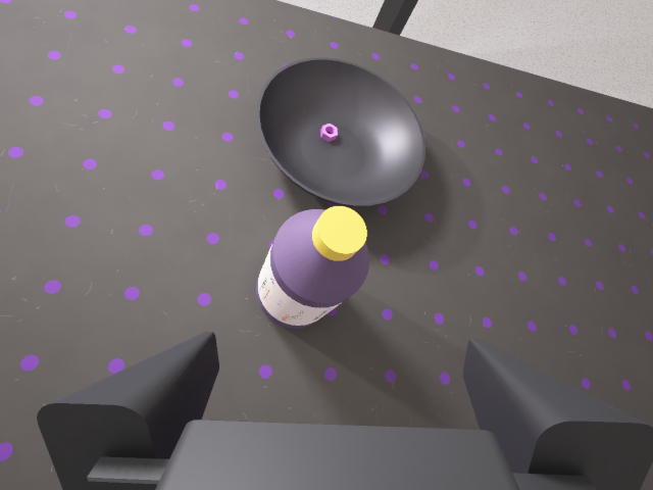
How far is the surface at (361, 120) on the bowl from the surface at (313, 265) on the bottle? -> 25.4 cm
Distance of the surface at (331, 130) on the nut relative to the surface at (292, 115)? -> 4.4 cm
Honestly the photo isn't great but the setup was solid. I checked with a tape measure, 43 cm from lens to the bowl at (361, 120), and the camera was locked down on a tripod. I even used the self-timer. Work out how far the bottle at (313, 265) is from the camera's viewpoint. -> 23.2 cm
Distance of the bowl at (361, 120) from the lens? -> 43 cm
